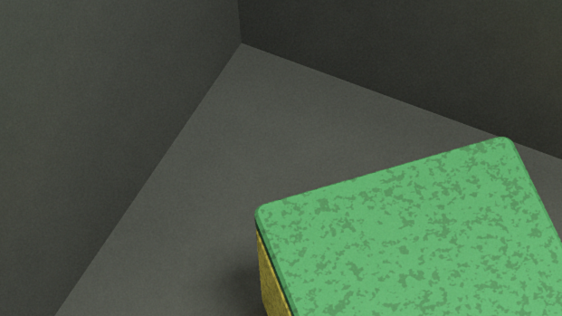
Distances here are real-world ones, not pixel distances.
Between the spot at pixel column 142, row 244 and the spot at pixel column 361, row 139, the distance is 70 mm.
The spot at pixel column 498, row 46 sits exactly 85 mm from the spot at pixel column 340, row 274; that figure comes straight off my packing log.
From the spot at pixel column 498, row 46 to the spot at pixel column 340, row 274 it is 85 mm.
